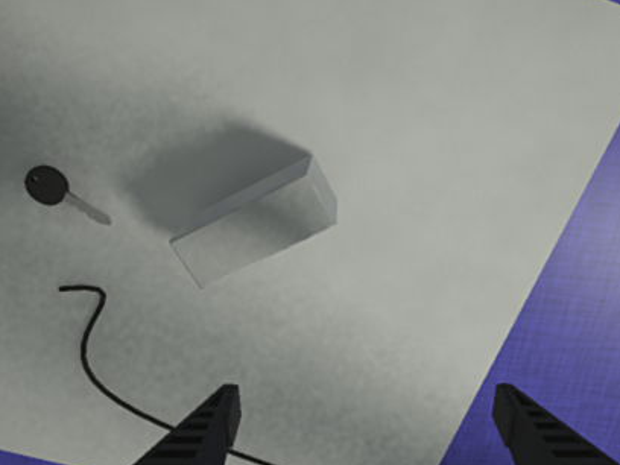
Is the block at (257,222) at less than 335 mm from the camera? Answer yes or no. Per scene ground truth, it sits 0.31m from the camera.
yes
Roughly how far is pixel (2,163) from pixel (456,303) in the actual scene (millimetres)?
about 407 mm
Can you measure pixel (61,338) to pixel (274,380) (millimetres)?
about 207 mm
